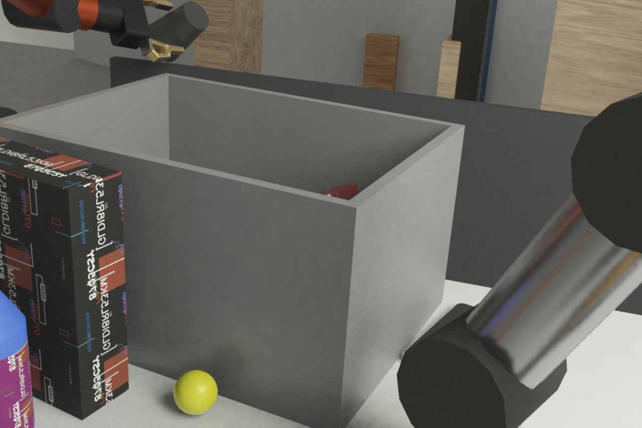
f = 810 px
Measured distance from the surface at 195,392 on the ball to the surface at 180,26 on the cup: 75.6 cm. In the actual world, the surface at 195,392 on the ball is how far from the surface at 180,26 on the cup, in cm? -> The stated value is 75.6 centimeters.
